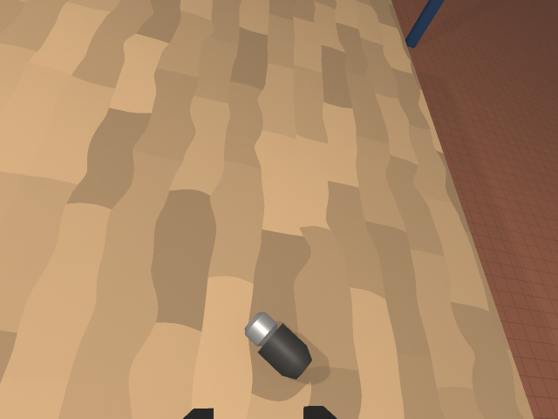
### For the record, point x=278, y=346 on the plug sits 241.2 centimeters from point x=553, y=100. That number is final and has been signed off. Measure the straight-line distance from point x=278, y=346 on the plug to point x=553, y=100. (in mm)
2412 mm

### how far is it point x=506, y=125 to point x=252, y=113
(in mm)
around 1768 mm

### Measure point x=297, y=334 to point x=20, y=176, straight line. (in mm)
around 195 mm

